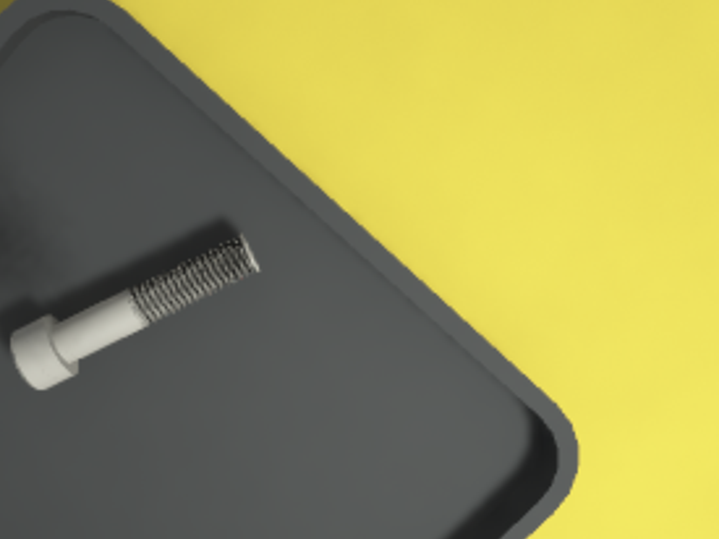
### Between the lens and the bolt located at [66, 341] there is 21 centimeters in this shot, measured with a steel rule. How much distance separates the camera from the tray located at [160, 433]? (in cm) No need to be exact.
24 centimeters.

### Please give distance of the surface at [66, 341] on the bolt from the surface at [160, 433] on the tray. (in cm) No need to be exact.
4 centimeters.

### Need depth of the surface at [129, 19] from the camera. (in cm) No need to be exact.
20 centimeters.

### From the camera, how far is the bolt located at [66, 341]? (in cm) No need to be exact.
21 centimeters.

